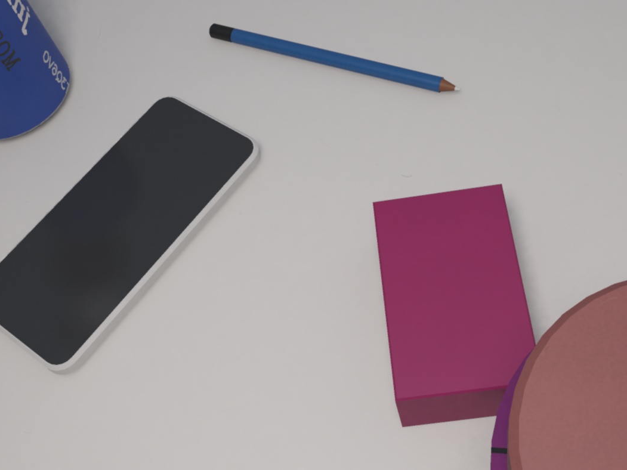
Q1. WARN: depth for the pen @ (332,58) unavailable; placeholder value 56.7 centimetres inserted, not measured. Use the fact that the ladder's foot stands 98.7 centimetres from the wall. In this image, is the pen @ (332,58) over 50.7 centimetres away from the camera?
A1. No.

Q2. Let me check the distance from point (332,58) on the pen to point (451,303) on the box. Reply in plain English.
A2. 16.4 centimetres or so.

